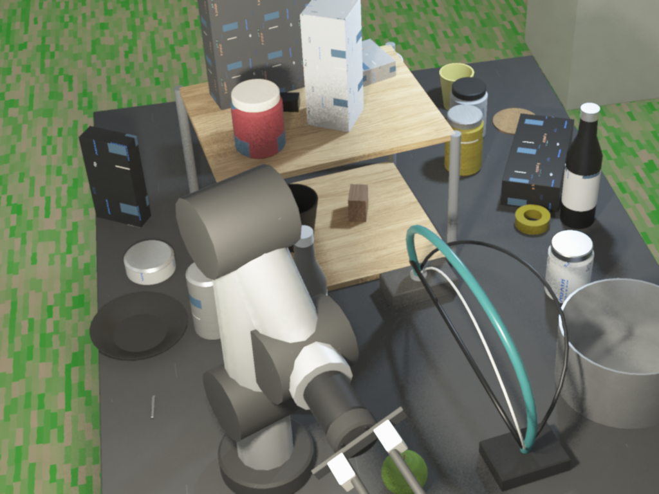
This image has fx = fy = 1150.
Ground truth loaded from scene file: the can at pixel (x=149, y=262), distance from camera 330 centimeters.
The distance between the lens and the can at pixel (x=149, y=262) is 330 centimeters.
